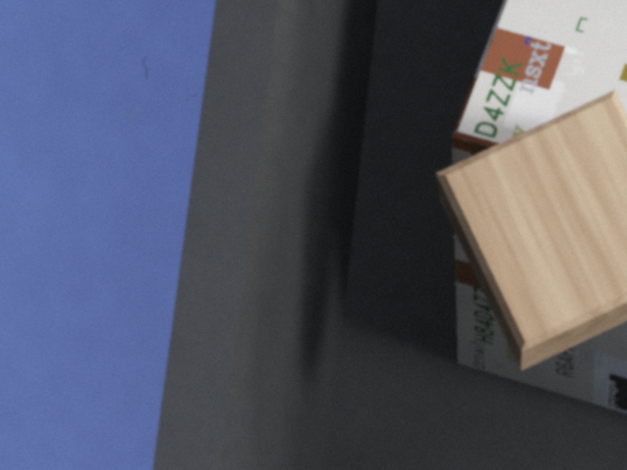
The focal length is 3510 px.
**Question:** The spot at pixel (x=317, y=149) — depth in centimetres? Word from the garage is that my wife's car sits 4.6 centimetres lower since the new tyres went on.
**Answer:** approx. 60.7 centimetres

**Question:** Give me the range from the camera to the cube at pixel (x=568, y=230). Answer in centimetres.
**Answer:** approx. 56.4 centimetres

